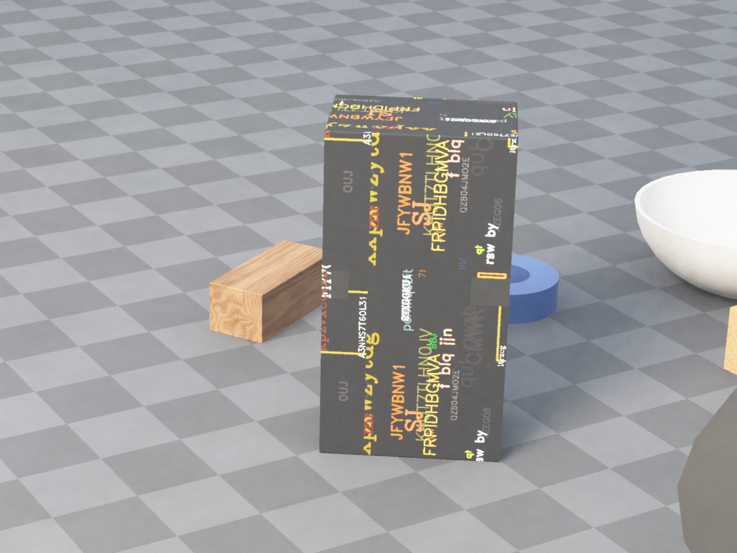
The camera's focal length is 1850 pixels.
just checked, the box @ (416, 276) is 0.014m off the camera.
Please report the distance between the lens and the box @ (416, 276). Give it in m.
Roughly 0.907m. The 0.014m figure must have the wrong number or unit.

